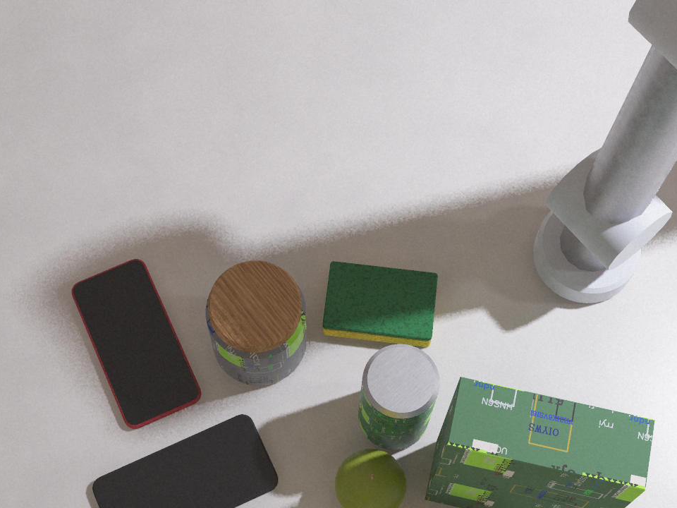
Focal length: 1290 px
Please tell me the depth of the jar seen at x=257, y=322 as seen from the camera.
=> 44.2 inches
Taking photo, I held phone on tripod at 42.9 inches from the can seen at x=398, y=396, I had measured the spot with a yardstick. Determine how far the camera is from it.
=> 42.9 inches
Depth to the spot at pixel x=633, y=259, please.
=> 48.6 inches
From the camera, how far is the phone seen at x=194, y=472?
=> 46.3 inches
